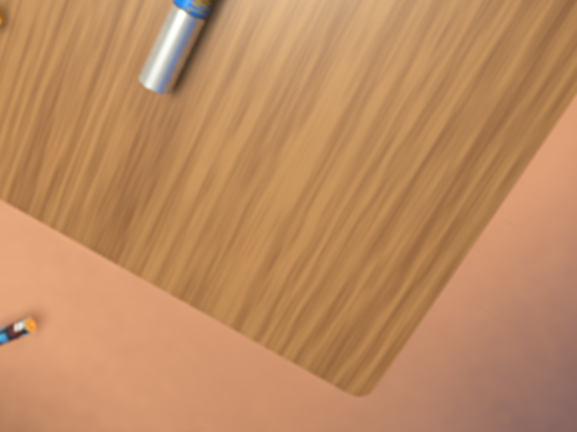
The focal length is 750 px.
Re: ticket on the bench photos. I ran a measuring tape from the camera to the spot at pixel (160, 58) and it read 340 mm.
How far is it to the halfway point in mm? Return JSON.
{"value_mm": 170}

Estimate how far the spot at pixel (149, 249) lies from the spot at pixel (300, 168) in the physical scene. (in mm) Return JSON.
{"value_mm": 94}

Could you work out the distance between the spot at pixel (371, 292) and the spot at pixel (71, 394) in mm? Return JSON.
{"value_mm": 193}

